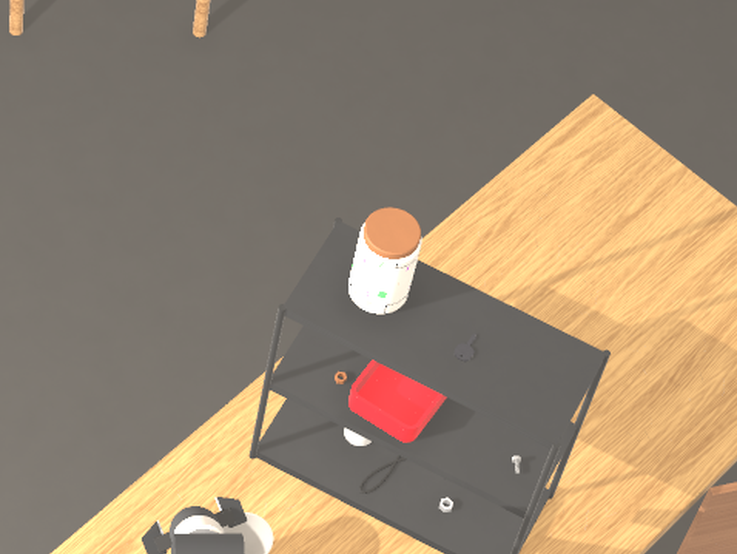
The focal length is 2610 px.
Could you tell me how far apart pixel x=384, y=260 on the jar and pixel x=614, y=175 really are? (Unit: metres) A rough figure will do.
1m.
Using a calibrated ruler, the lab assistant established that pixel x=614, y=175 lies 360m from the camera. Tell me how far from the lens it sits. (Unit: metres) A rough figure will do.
That 360m doesn't fit this picture. I'd estimate 4.5m.
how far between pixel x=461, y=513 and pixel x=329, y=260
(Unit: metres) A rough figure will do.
0.5m.
